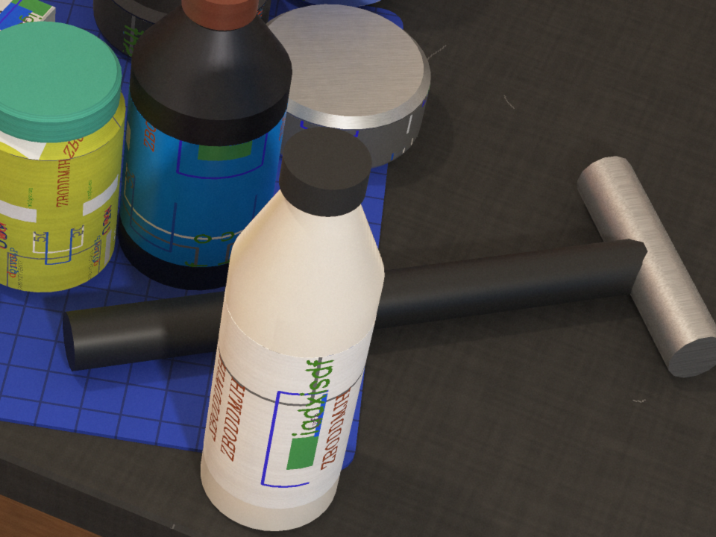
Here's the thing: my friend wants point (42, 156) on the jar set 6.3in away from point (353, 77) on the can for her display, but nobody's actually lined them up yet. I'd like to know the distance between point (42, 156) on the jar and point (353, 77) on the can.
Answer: 7.3in
